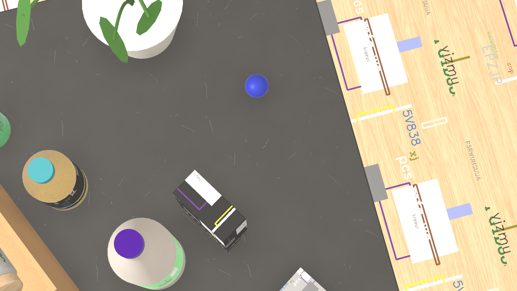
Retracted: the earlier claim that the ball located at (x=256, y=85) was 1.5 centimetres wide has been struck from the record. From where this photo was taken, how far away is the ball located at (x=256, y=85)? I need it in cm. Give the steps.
Real span ≈ 3.0 cm
Edge pixels: (245, 86), (268, 86)
Apparent span = 268 - 245 = 23 px
Focal length ≈ 1060 px
Depth = focal length × real span / apparent span = 1060 × 3.0 / 23 = 138.3 cm
